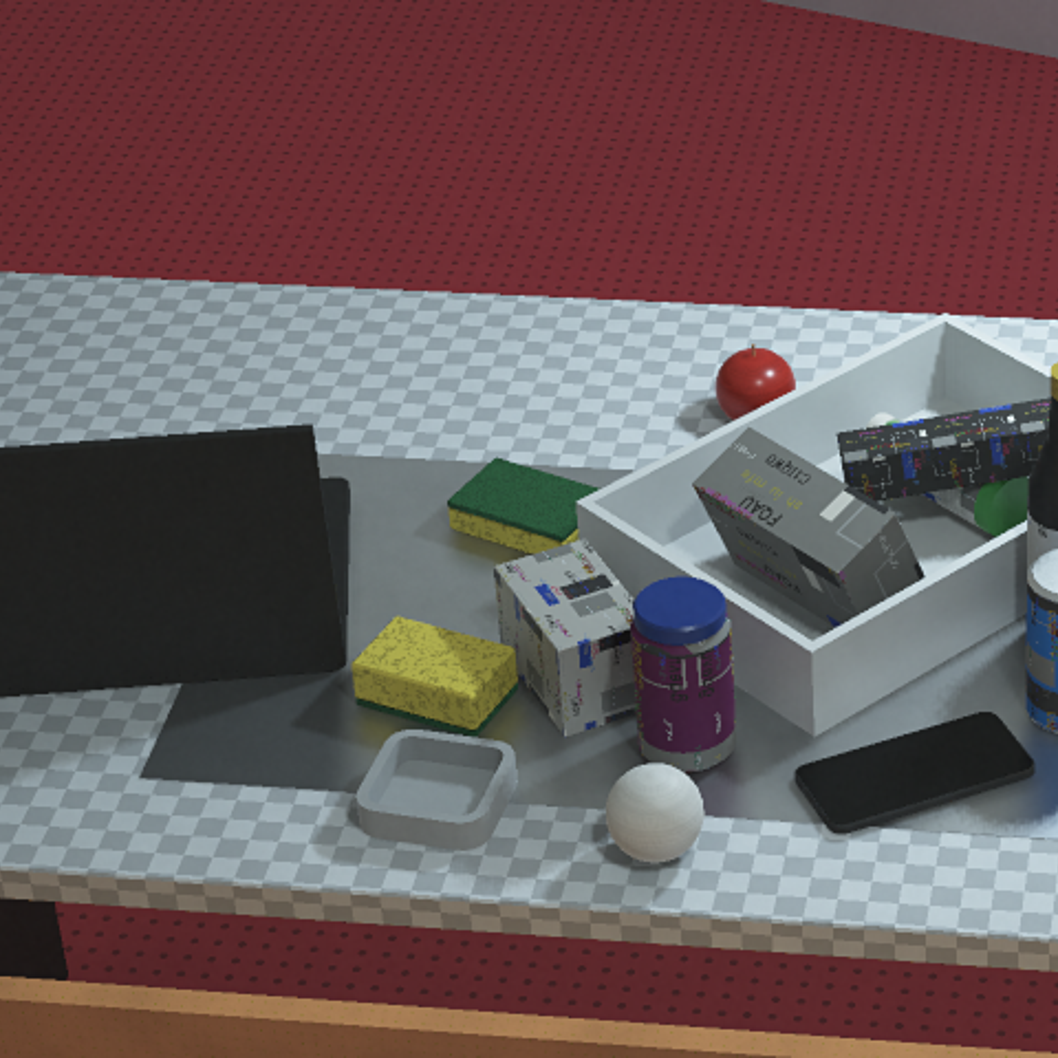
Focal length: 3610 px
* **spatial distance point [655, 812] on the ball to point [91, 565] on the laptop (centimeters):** 46
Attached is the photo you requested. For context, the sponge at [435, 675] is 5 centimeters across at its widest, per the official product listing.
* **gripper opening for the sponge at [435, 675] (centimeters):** 5
